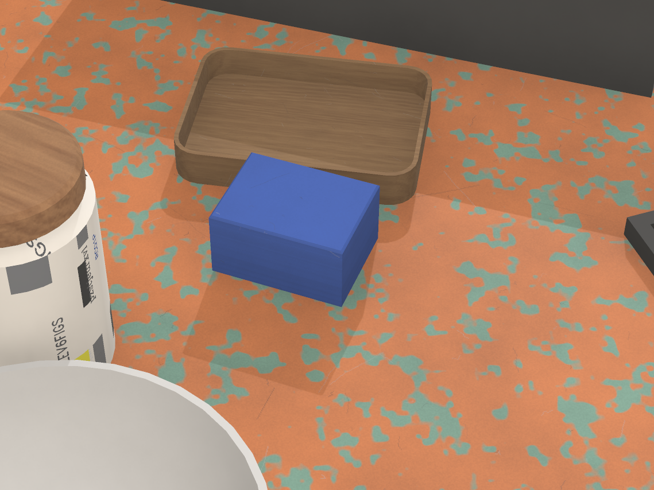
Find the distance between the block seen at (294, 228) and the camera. Maybe 639 millimeters.
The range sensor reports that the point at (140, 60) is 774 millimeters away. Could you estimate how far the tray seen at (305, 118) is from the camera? 737 millimeters.
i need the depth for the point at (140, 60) The depth is 774 millimeters.
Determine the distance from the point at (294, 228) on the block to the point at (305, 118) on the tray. 111 millimeters
